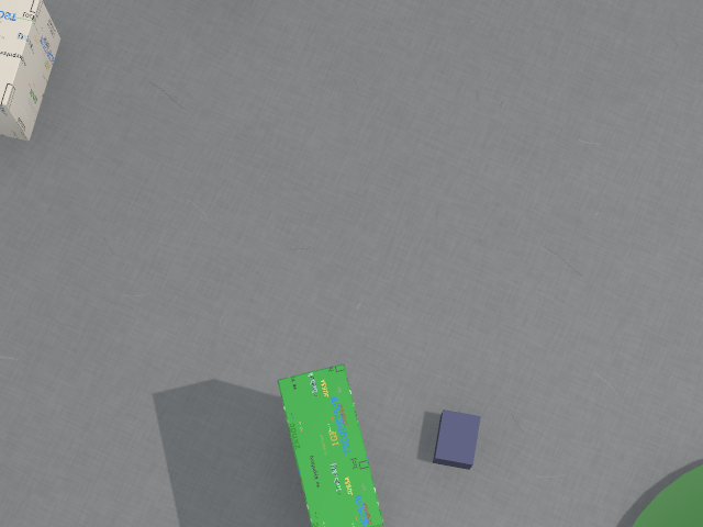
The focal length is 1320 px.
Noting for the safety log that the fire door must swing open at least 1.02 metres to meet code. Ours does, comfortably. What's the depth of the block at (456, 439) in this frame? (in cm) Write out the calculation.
Actual size ≈ 2.6 cm
Endpoints: (437, 436), (476, 442)
Apparent size = sqrt((476 - 437)^2 + (442 - 436)^2) = 39 px
Depth = focal length * actual size / apparent size = 1320 * 2.6 / 39 = 88.0 cm
